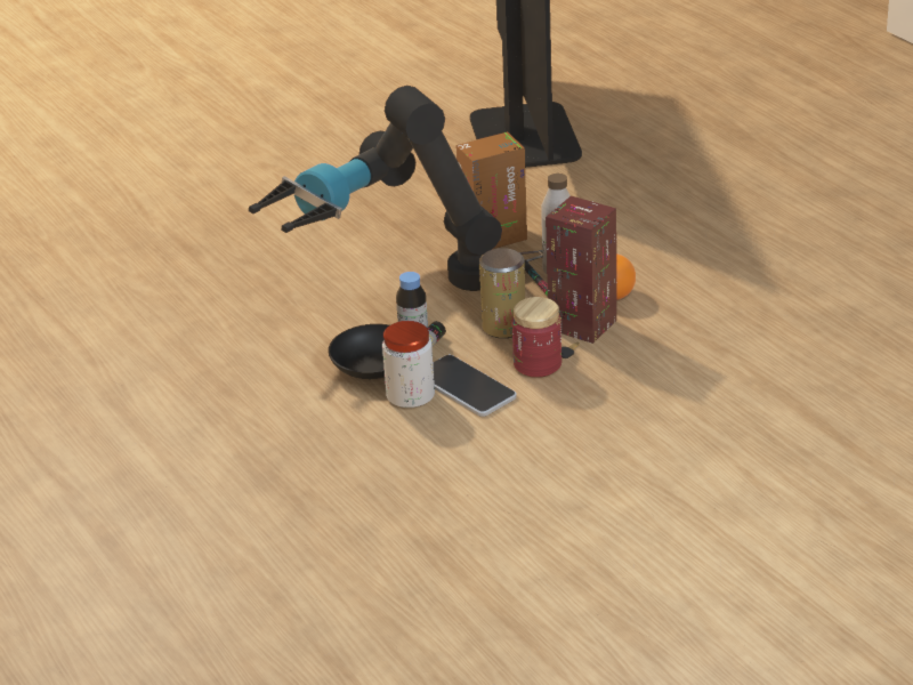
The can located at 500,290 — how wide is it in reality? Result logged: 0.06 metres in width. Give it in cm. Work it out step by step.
Actual size ≈ 6.0 cm (from the question)
So the width is 6.0 cm.
